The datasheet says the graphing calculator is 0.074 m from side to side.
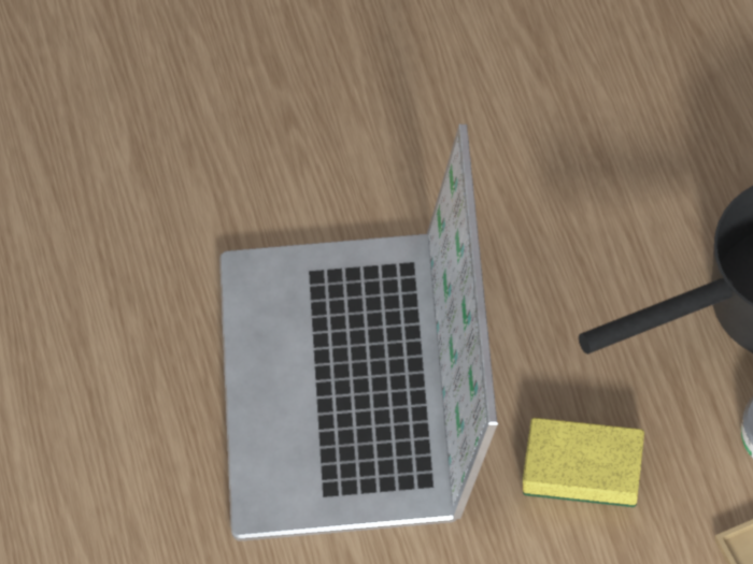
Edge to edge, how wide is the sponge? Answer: 0.08 m
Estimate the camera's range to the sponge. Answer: 2.4 m
